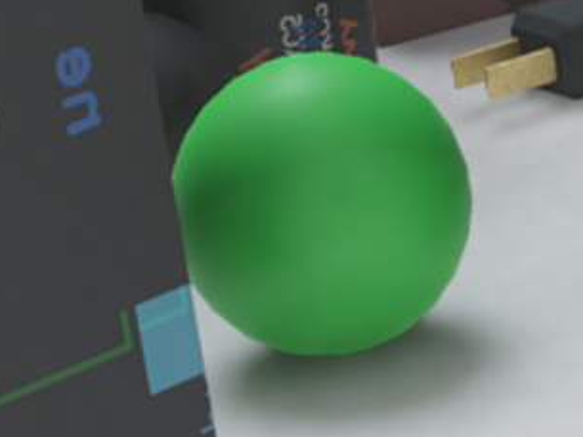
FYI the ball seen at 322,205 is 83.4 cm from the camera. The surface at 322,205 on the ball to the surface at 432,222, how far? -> 2.1 cm
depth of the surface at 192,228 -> 84.7 cm
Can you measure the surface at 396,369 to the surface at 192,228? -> 4.3 cm
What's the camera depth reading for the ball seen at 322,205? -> 83.4 cm
